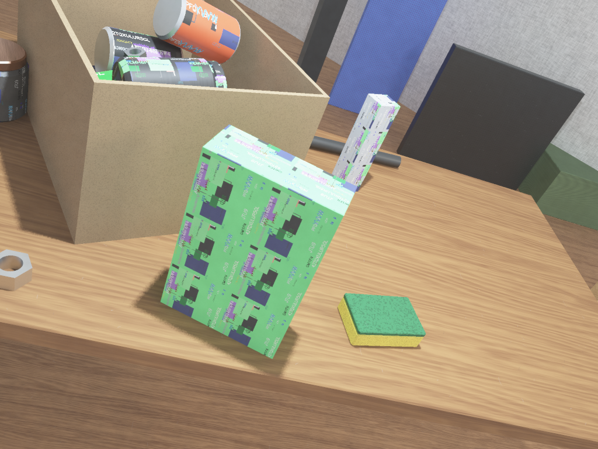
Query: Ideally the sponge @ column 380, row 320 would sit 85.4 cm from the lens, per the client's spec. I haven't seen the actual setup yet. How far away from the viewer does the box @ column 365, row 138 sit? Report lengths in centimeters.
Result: ~89.2 cm
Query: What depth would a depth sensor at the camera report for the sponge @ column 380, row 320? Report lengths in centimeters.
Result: ~69.2 cm
